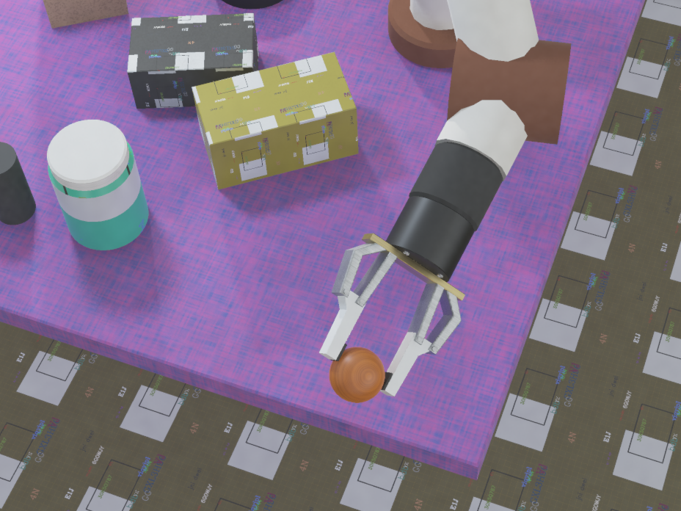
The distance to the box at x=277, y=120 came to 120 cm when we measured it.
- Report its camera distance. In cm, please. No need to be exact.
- That's given as 120 cm.
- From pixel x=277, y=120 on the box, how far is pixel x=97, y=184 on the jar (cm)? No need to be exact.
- It comes to 18 cm.
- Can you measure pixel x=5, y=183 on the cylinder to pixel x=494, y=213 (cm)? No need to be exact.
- I get 44 cm.
